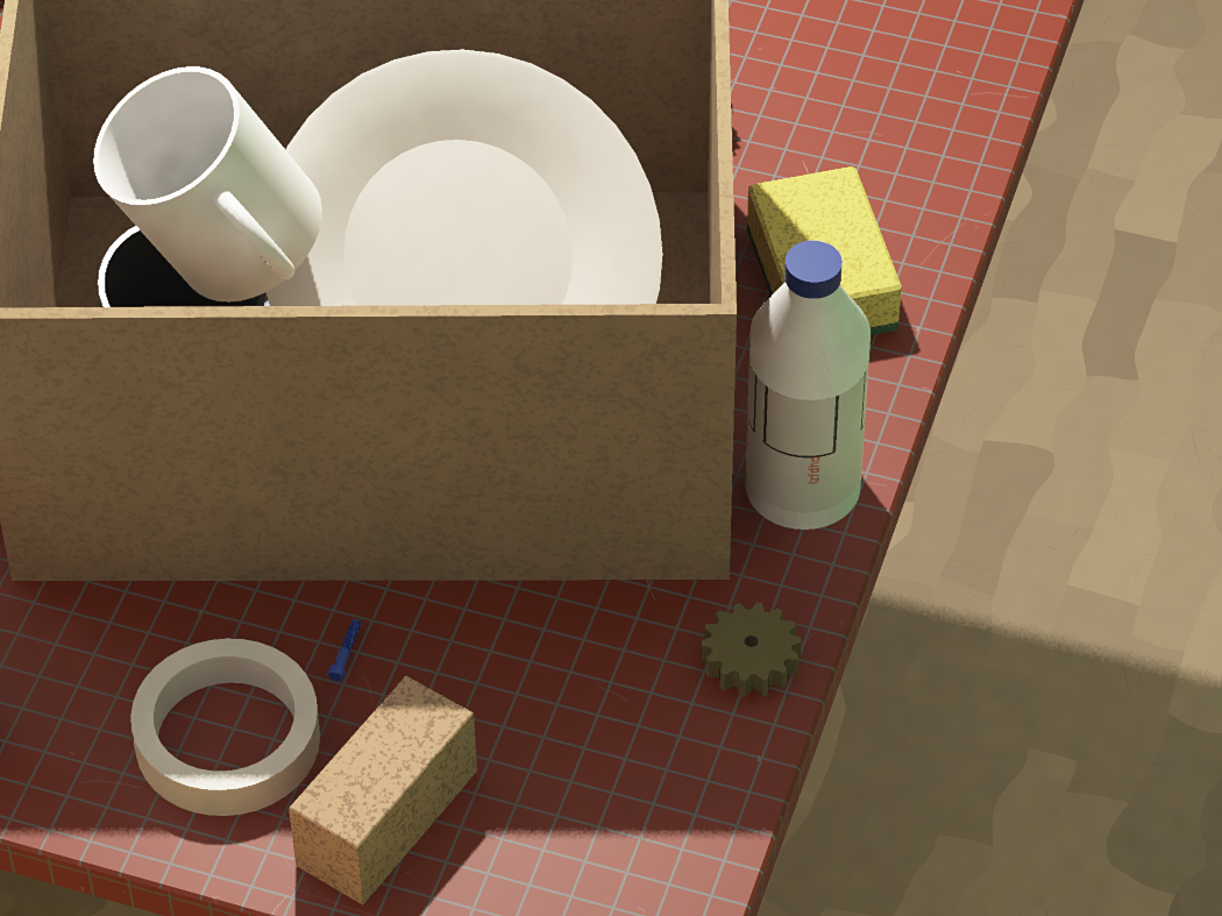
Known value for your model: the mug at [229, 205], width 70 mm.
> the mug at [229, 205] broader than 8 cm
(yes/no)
No.
